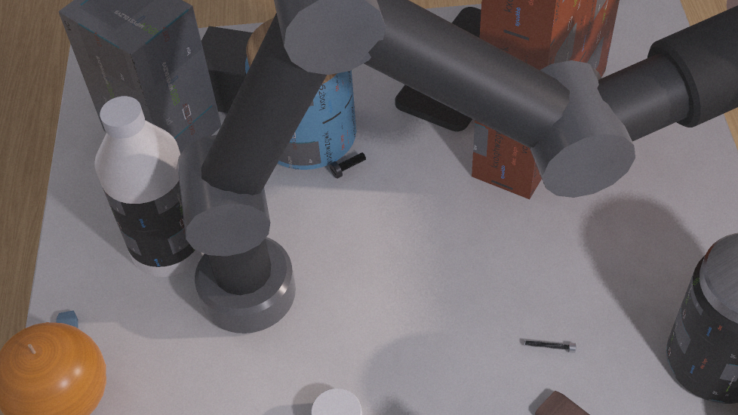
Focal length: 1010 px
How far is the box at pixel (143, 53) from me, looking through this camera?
Roughly 31.7 inches.

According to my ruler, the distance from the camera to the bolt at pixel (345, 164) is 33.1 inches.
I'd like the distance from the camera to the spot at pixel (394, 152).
The depth is 33.8 inches.

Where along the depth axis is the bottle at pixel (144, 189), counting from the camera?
27.8 inches from the camera.

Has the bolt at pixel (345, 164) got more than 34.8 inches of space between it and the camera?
No.

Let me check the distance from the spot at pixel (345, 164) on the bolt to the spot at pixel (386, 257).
3.7 inches

